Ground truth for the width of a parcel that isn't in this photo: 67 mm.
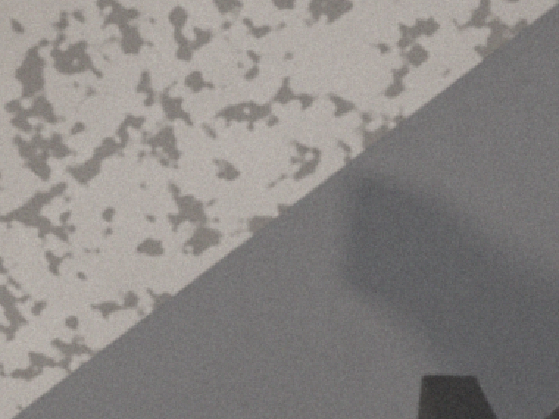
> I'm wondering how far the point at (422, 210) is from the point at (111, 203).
That's roughly 59 mm.
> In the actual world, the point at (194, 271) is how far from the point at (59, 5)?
Approximately 58 mm.
